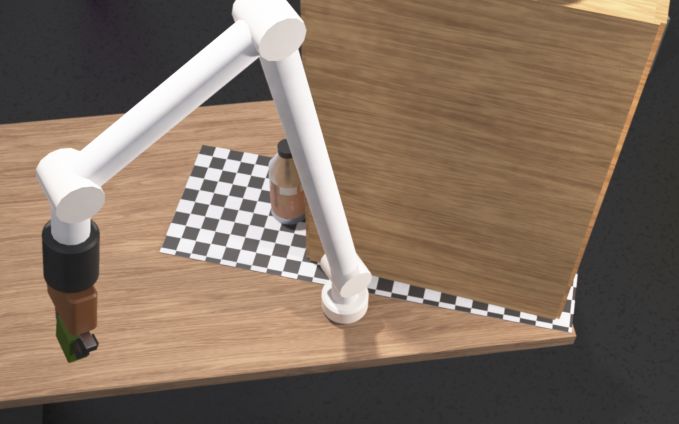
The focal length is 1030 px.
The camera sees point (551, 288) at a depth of 1.52 meters.
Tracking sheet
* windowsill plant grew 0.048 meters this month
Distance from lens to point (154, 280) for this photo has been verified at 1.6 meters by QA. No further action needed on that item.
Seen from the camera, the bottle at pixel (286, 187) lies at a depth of 1.59 meters.
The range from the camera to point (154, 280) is 1.6 meters.
